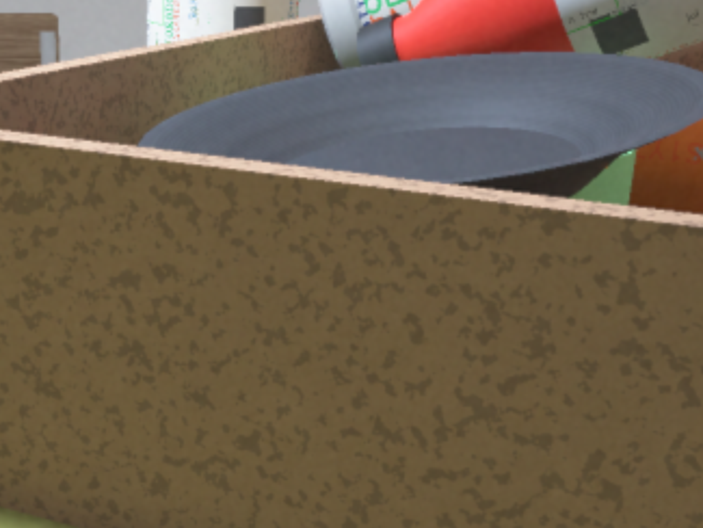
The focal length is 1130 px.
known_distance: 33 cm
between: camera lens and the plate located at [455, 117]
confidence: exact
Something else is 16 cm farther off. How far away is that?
49 cm.
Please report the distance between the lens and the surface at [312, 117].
Roughly 33.1 cm.
